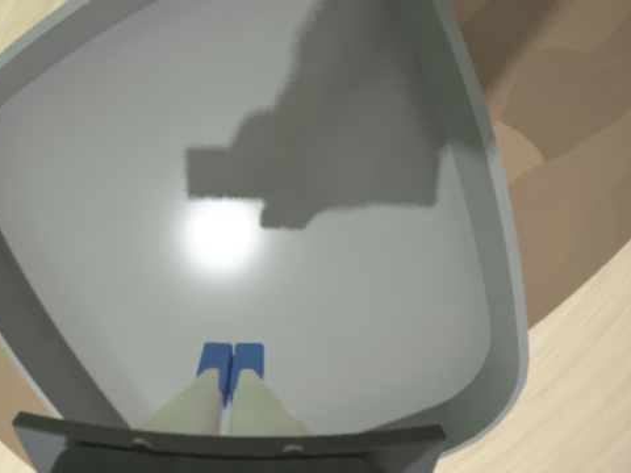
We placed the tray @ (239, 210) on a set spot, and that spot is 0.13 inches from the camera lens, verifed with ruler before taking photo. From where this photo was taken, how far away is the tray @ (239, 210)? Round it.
About 7 inches, going by the photo. Is 0.13 inches a typo?
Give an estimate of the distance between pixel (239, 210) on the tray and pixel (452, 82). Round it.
about 5 inches
